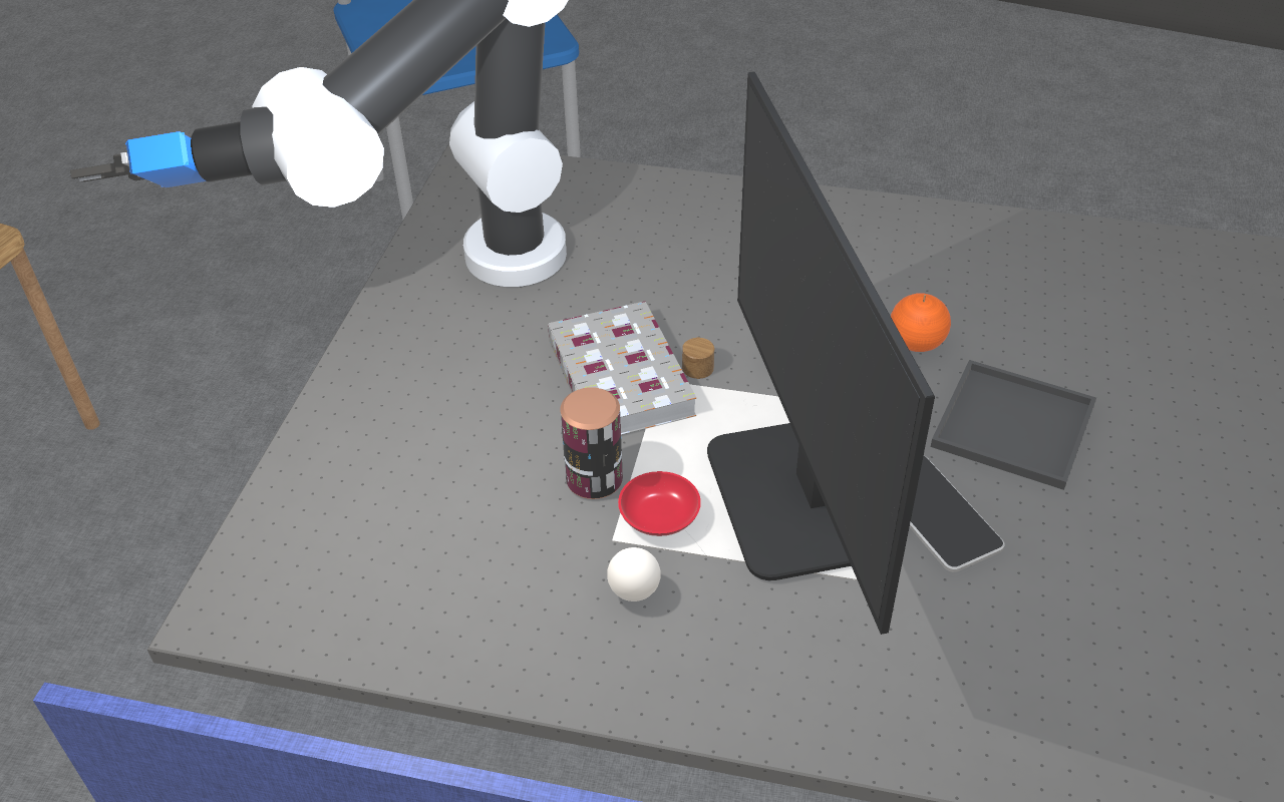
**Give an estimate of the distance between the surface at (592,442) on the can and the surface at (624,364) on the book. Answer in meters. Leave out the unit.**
0.21

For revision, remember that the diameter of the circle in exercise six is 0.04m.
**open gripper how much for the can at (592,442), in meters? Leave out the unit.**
0.06

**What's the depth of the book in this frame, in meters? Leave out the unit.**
1.6

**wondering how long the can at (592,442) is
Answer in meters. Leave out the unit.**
0.13

